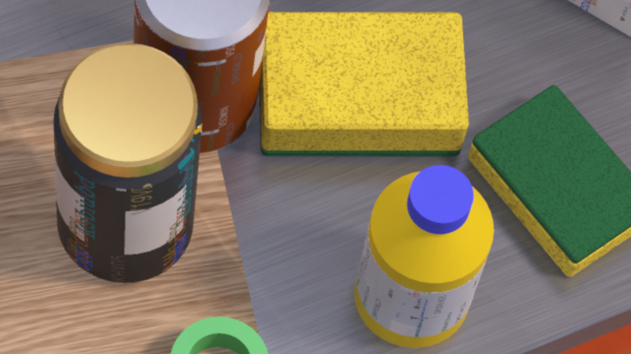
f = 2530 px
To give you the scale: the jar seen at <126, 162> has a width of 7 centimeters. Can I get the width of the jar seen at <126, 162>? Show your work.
Physical size = 7.0 cm (as stated)
Answer: 7.0 cm
